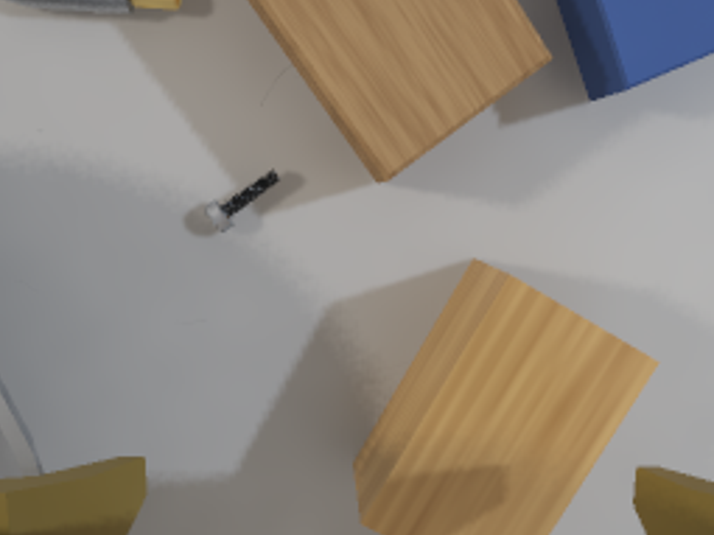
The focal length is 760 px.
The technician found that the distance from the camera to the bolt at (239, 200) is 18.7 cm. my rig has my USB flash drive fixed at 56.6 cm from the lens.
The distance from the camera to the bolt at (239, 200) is 18.7 cm.
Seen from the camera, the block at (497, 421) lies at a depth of 16.2 cm.
